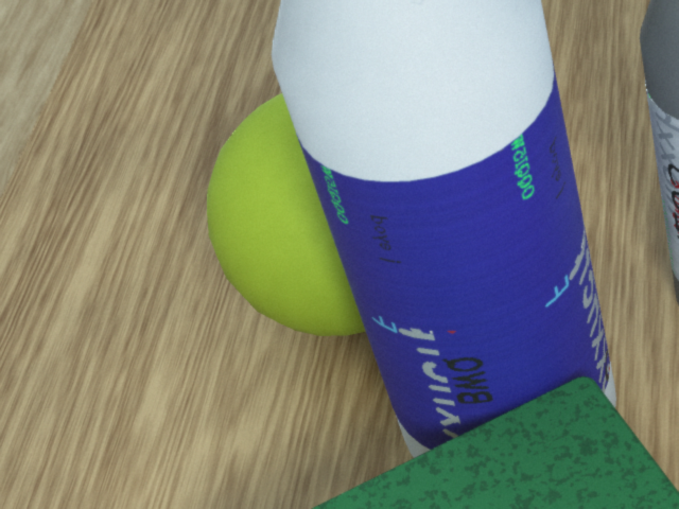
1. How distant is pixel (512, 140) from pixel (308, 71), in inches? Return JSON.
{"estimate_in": 1.9}
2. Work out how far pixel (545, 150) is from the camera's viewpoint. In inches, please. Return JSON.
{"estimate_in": 14.1}
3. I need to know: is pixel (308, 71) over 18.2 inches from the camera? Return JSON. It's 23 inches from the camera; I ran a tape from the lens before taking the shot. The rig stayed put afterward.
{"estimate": true}
